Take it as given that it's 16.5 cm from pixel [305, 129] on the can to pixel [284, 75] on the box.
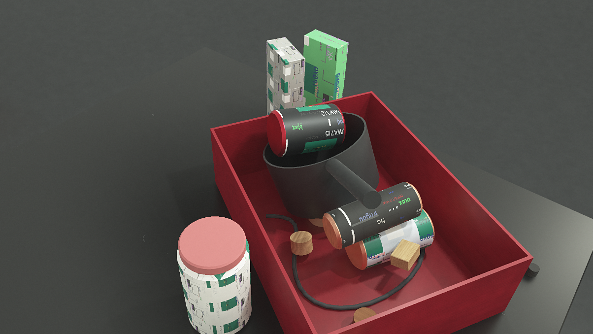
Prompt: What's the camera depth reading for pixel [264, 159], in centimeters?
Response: 88.2 cm

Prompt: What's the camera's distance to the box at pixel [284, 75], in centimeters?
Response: 98.2 cm

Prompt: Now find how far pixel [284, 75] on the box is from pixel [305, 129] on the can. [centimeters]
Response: 16.5 cm

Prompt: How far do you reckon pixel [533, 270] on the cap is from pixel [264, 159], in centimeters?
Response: 48.4 cm

